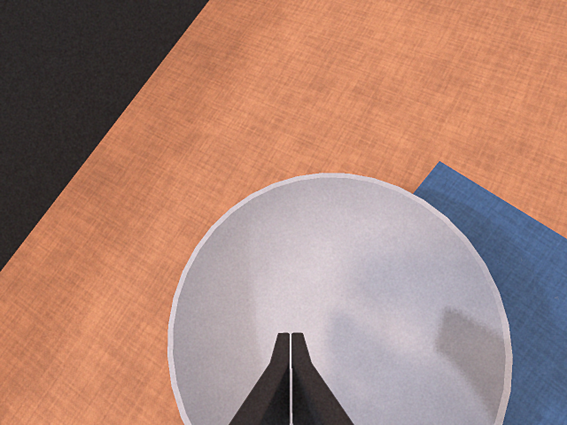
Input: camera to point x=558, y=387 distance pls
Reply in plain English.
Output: It's 19.7 cm away.
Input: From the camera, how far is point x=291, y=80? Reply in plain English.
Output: I'd estimate 29.3 cm.
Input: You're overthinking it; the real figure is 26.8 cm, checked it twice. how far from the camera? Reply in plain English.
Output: It's 26.8 cm away.
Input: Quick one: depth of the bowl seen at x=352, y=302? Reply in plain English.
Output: It's 20.4 cm away.
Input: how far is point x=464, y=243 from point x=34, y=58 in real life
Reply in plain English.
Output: It comes to 42.4 cm.
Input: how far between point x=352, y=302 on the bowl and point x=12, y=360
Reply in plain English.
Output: It comes to 21.7 cm.
